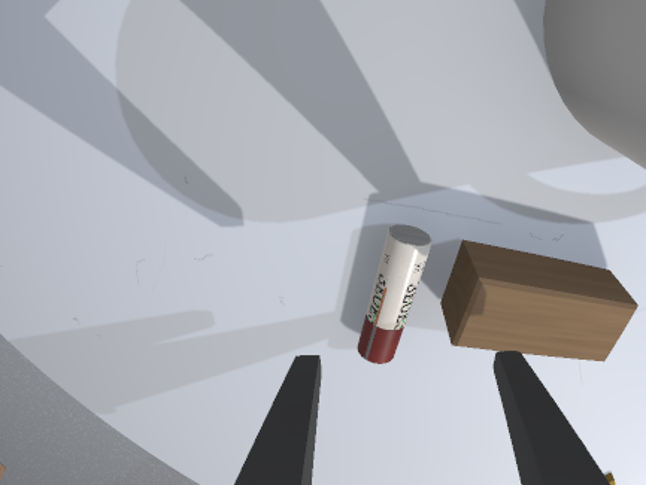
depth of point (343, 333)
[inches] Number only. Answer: 6.5
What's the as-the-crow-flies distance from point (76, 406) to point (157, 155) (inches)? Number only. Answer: 53
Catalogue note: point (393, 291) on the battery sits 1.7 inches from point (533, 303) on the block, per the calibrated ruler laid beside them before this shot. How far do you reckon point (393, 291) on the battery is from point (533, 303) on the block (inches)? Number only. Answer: 1.7
